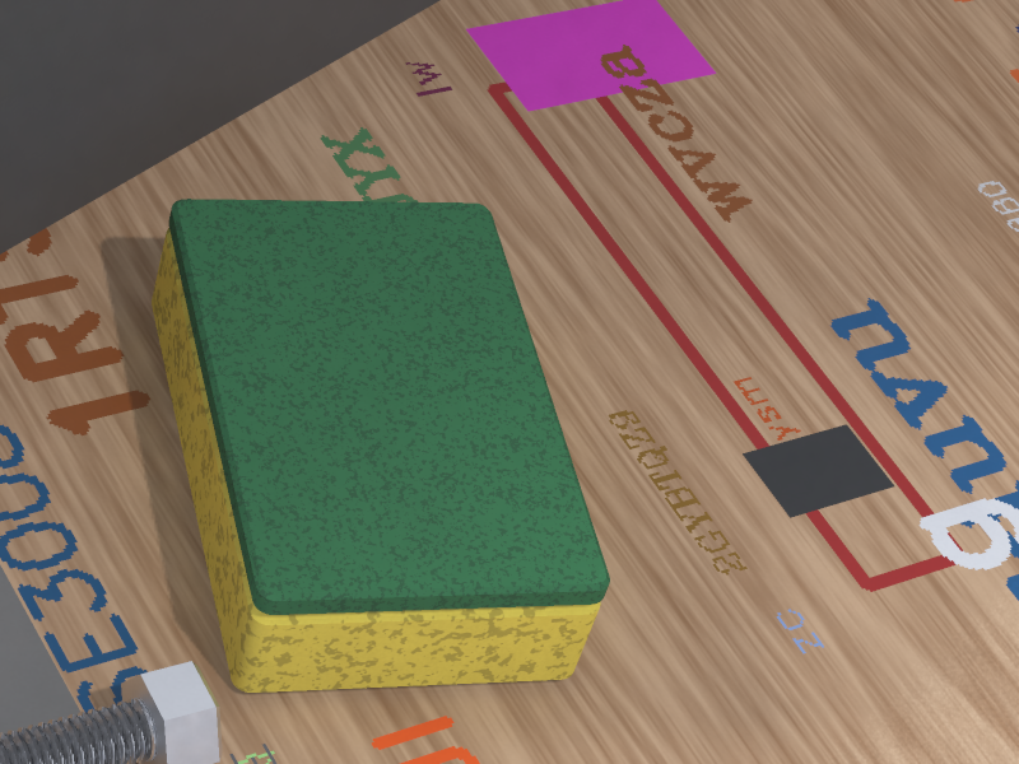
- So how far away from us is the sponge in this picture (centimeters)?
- 56.1 cm
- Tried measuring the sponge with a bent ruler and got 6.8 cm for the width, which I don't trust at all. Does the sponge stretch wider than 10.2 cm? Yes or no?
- No
